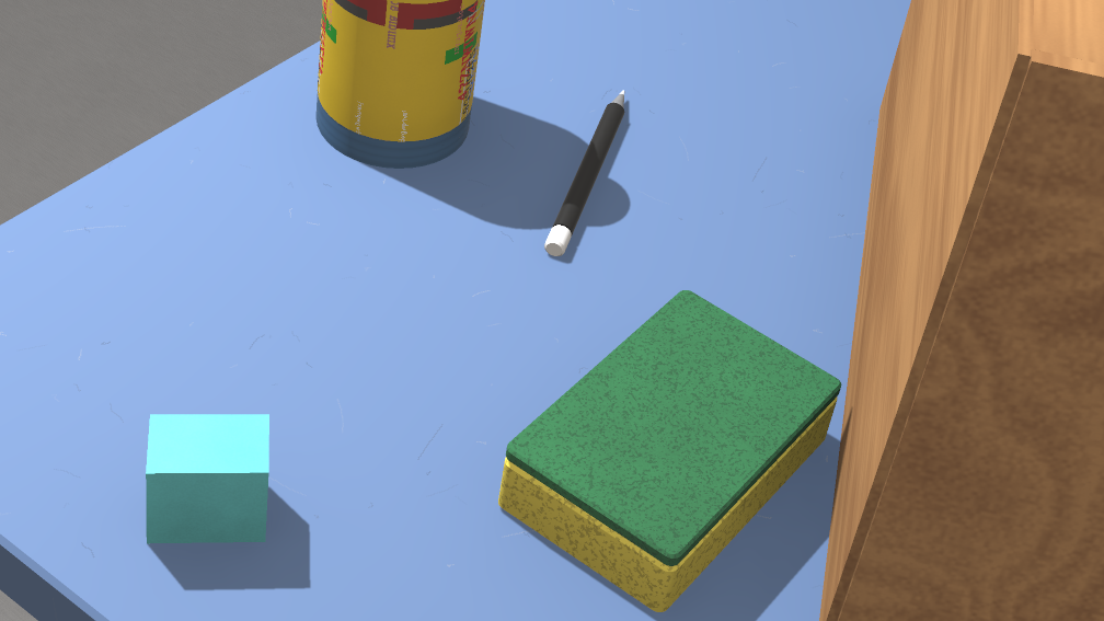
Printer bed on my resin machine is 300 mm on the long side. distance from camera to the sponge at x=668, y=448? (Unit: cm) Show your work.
Physical span ~ 7.9 cm
Edge pixels: (591, 370), (750, 518)
Span in the image = sqrt((750 - 591)**2 + (518 - 370)**2) = 217 px
Focal length ~ 1950 px
Depth = focal length * physical span / span in the image = 1950 * 7.9 / 217 = 71.0 cm
